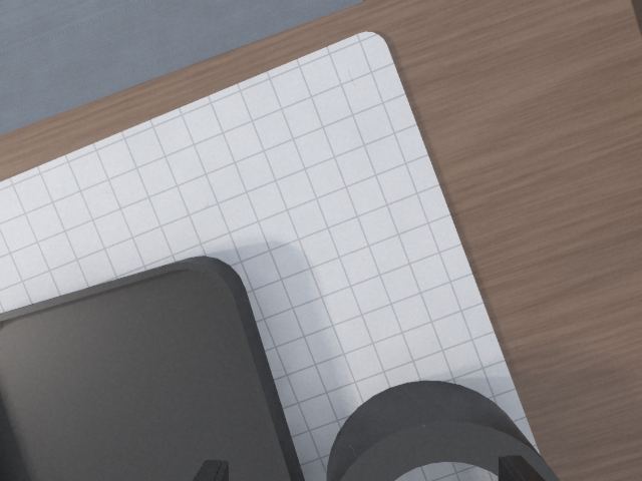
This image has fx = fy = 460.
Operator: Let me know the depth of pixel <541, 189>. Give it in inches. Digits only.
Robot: 9.7
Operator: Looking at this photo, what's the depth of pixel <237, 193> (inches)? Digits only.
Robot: 9.8
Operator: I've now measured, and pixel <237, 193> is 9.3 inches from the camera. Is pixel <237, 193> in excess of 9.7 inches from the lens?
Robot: No
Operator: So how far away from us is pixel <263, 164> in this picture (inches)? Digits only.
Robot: 9.2
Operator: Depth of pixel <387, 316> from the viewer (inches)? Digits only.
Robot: 9.4
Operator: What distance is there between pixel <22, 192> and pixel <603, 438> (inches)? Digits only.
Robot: 12.9
